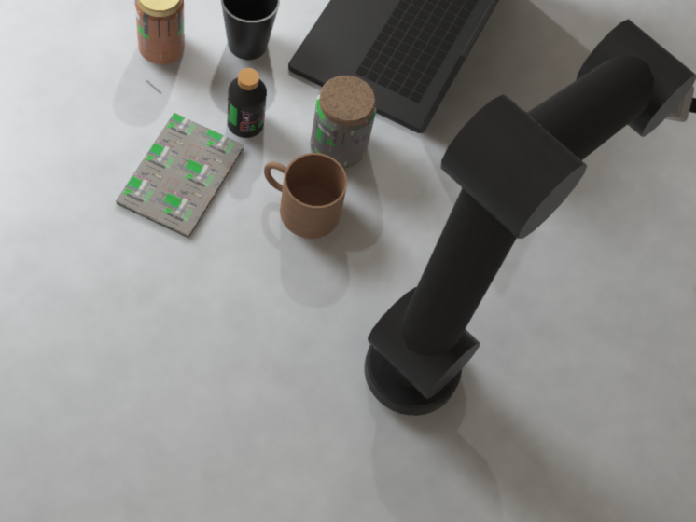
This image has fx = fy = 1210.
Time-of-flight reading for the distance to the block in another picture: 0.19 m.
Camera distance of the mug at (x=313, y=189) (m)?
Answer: ~1.81 m
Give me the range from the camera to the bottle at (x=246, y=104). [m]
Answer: ~1.76 m
